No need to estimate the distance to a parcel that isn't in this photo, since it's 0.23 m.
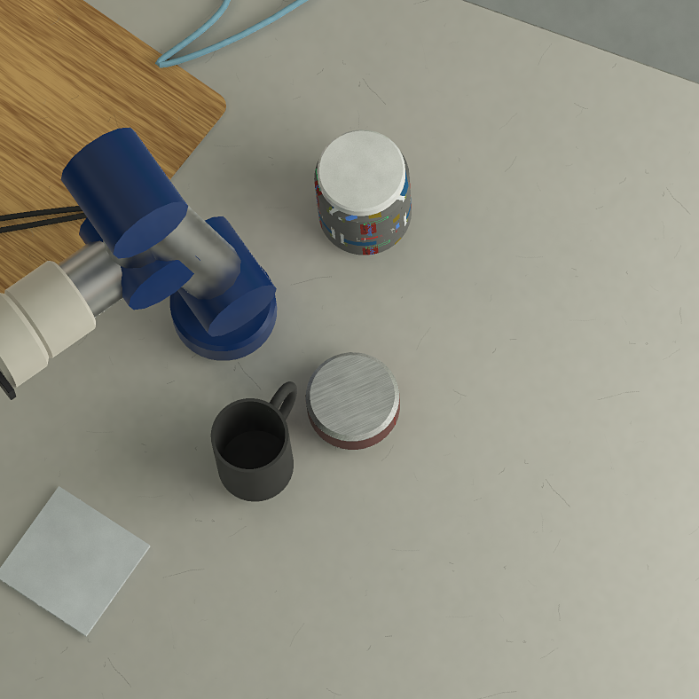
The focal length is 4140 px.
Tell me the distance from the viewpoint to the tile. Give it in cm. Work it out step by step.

True size ≈ 10.0 cm
Edges: (28, 529), (116, 592)
Size in pixels = √((116 − 28)² + (592 − 529)²) = 108 px
Distance = focal length × true size / size in pixels = 4140 × 10.0 / 108 = 383.3 cm
